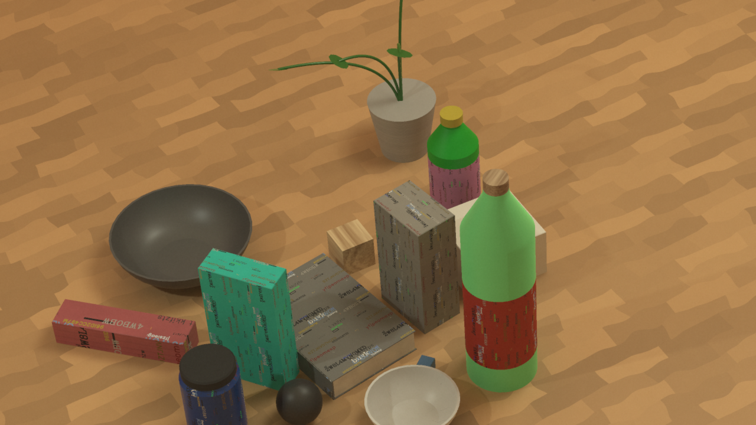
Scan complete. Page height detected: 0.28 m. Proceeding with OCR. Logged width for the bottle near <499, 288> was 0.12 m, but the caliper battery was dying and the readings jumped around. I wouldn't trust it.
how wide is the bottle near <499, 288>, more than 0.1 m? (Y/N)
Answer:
N
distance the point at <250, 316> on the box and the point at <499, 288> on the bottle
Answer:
0.31 m
